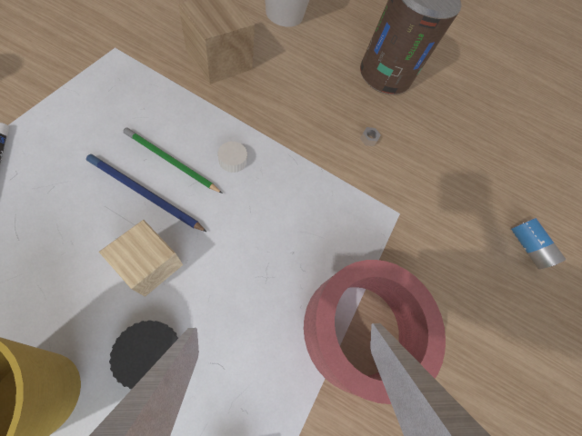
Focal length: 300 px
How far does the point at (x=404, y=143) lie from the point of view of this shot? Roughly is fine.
Around 0.38 m.
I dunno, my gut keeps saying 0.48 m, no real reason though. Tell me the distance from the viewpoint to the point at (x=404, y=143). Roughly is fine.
Around 0.38 m.
